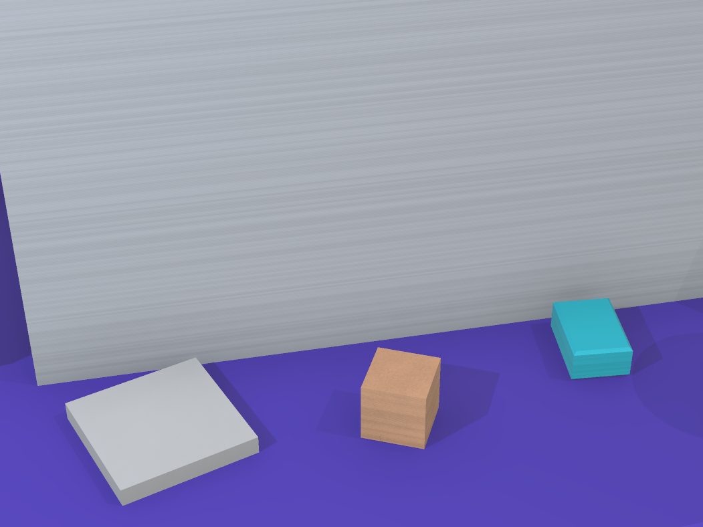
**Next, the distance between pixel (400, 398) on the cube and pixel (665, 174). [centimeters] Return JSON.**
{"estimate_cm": 16.7}

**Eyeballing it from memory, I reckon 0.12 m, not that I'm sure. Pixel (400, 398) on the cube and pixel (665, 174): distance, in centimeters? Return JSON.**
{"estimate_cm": 16.7}

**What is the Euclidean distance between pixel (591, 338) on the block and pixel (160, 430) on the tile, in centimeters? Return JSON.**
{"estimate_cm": 19.8}

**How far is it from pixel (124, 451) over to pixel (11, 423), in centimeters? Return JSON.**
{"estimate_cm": 6.1}

